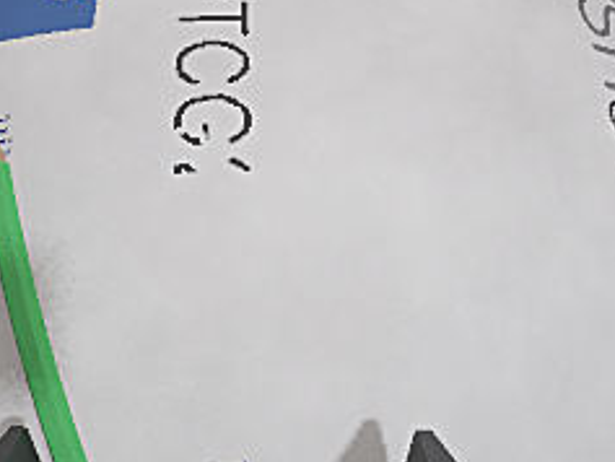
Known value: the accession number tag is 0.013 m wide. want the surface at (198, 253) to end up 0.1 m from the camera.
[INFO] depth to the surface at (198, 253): 0.14 m
